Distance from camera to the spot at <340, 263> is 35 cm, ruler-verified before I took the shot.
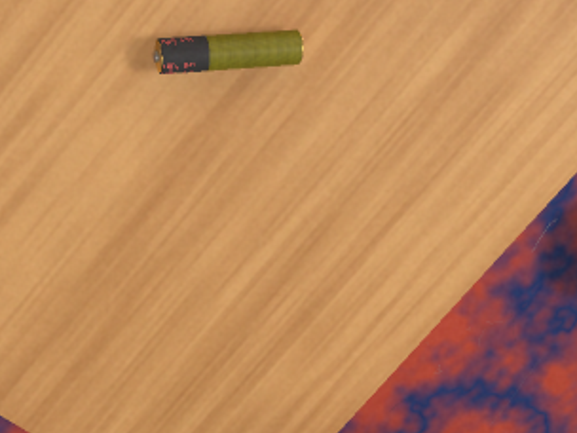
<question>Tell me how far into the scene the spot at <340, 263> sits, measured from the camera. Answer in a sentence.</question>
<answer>It's 35 cm.</answer>
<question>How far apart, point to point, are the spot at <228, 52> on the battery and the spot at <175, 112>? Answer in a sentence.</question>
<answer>I get 3 cm.</answer>
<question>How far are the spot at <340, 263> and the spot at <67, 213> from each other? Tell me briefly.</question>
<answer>Straight line: 10 cm.</answer>
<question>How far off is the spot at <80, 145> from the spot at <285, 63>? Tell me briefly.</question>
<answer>Straight line: 7 cm.</answer>
